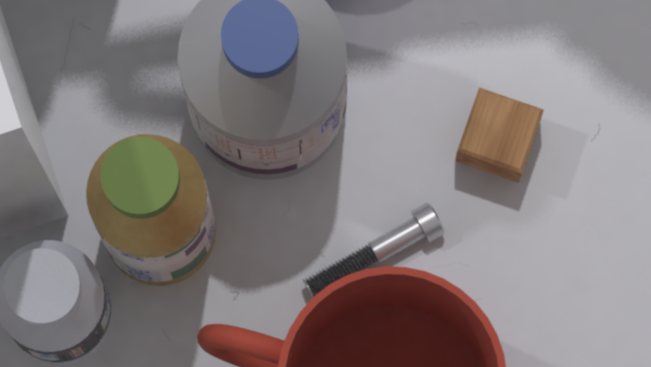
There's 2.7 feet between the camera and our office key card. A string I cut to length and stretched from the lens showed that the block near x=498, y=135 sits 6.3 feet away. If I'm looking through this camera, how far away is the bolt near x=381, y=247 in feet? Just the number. 6.3
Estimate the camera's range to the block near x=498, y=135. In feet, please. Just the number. 6.3
